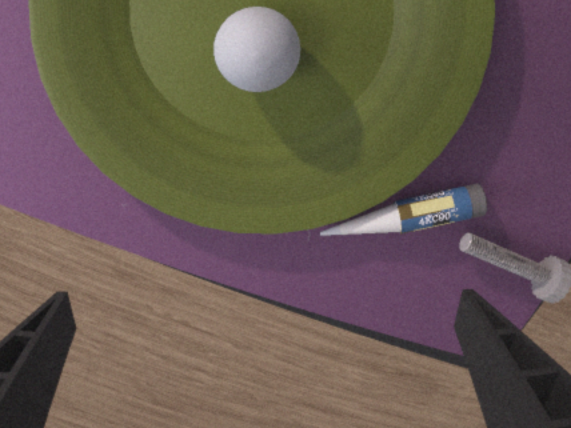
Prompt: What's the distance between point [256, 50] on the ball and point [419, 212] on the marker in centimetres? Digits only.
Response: 12.9

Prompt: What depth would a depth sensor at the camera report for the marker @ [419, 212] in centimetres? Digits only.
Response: 29

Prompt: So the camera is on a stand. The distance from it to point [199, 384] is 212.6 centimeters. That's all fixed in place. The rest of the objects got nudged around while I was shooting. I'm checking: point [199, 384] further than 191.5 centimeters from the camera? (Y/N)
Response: Y

